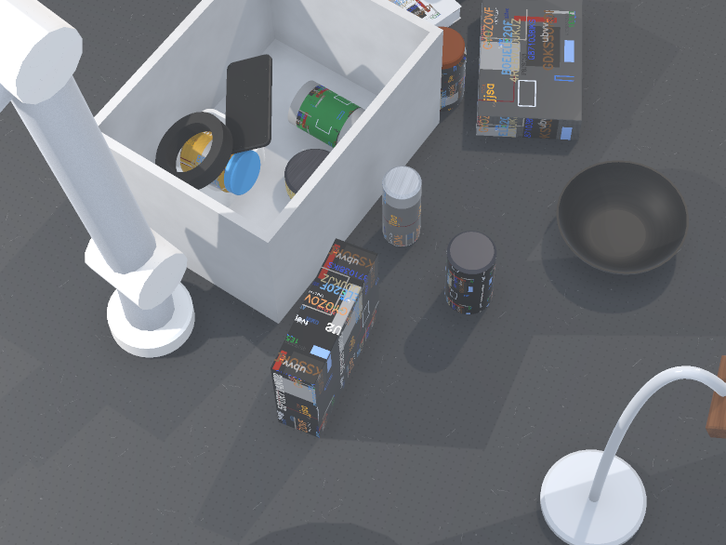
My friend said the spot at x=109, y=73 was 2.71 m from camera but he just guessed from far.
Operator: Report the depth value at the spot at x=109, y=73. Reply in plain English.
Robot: About 2.48 m.
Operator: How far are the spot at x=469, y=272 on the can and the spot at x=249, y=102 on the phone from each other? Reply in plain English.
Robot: The distance is about 0.39 m.
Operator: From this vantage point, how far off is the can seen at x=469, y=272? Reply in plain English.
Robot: 2.17 m or so.
